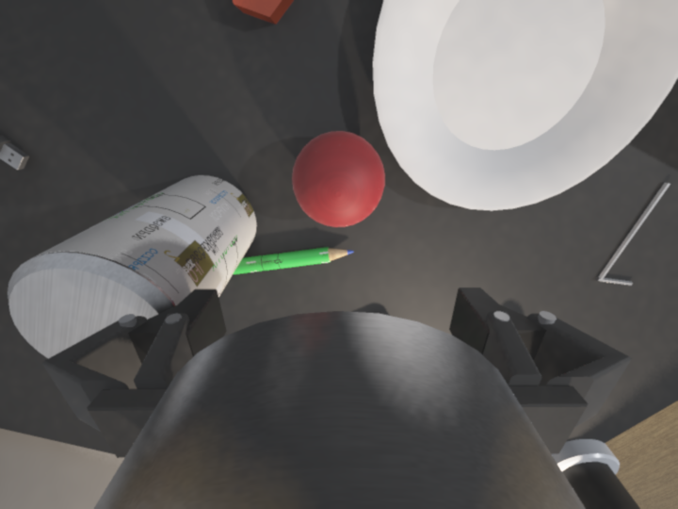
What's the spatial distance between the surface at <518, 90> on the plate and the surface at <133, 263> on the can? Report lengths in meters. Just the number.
0.224
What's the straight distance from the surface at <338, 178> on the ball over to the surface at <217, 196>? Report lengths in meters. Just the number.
0.08
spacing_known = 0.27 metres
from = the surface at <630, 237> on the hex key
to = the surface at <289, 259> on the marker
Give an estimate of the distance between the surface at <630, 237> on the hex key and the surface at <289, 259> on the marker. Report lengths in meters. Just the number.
0.27
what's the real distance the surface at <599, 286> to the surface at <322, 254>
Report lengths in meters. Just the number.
0.246
